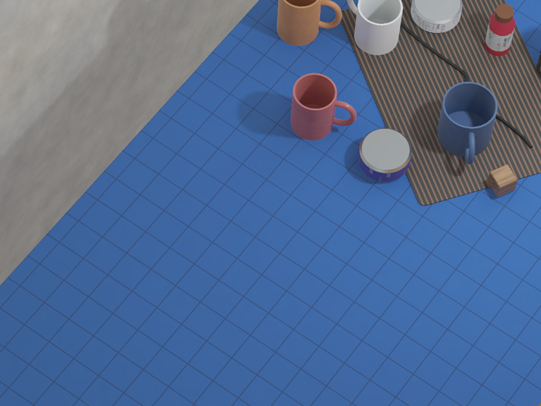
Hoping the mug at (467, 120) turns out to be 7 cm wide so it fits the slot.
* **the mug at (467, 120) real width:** 9 cm
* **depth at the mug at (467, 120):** 366 cm
